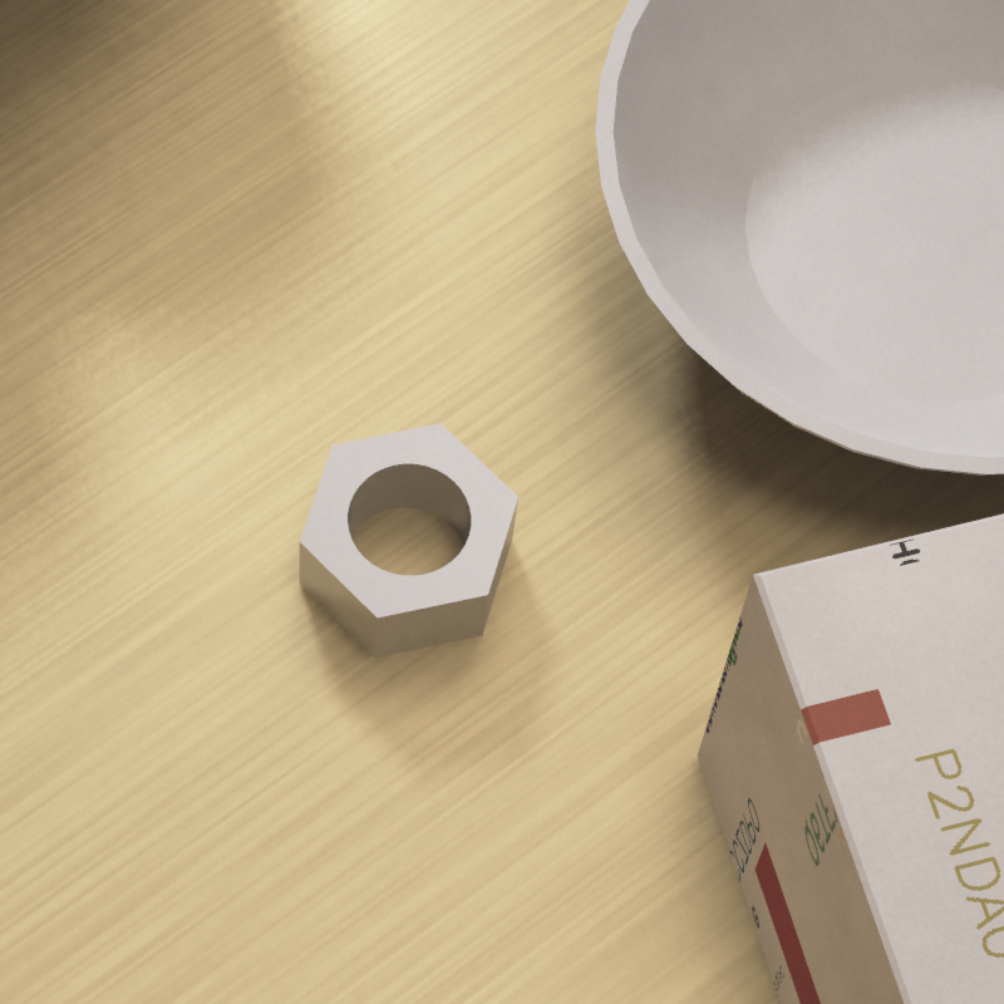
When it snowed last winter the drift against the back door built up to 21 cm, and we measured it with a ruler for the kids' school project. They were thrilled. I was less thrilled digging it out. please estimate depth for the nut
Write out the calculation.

Actual size ≈ 3.3 cm
Opposite edges: (311, 510), (502, 569)
Size in the image = √((502 − 311)² + (569 − 510)²) = 200 px
Focal length ≈ 3320 px
Depth = focal length × actual size / size in the image = 3320 × 3.3 / 200 = 54.8 cm
